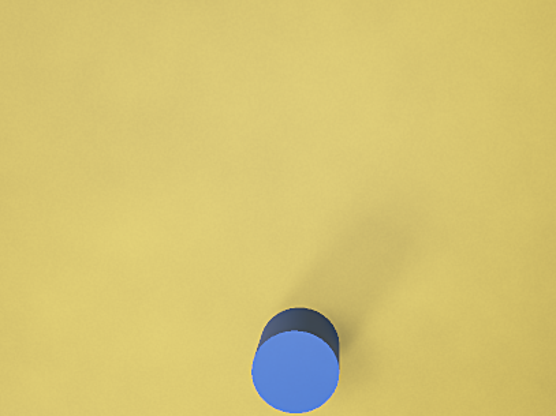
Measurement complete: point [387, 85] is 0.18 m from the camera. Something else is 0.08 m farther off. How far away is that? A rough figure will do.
0.26 m
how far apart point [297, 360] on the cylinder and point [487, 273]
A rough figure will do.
0.06 m
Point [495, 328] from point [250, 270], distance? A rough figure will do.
0.07 m
